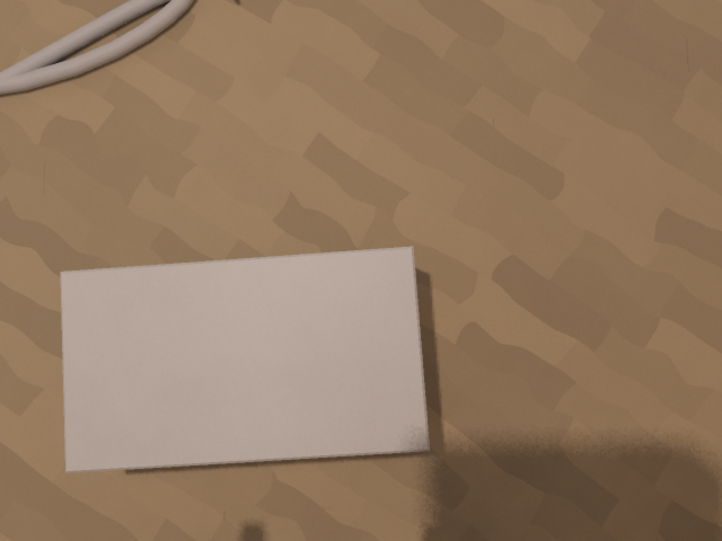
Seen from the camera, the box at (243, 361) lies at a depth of 20.4 cm.
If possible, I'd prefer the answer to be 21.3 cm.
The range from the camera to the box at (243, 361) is 20.4 cm.
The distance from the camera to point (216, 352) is 20.4 cm.
